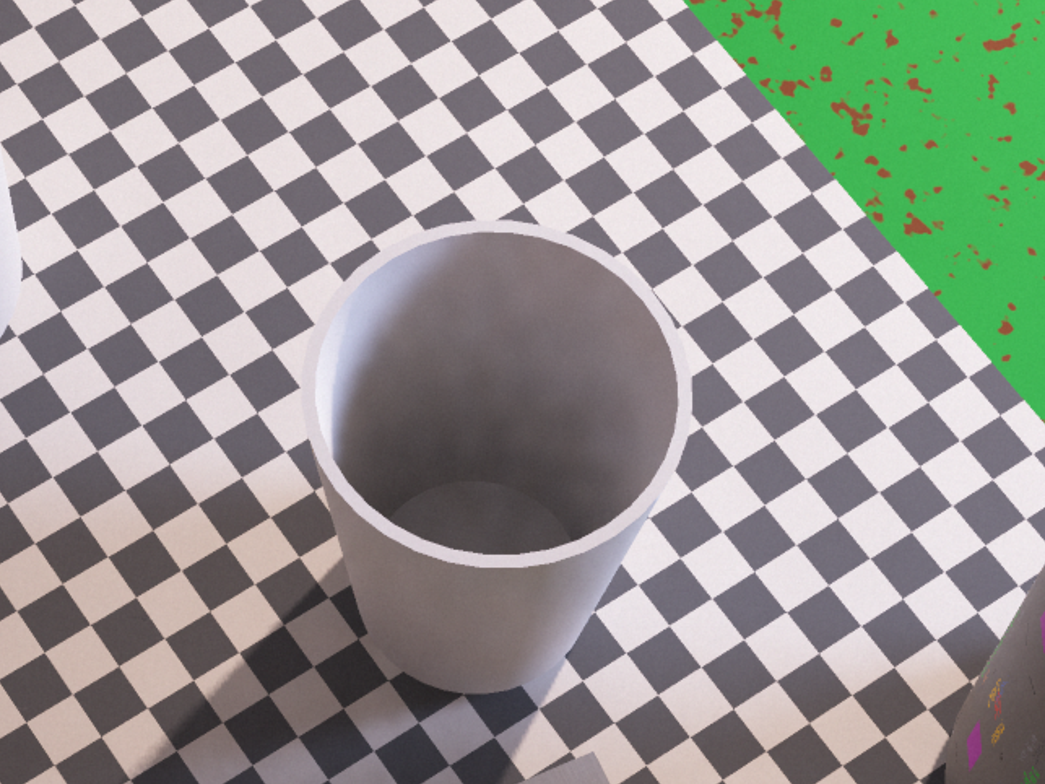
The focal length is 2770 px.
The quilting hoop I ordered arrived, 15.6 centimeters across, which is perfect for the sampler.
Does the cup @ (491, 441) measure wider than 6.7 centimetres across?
yes
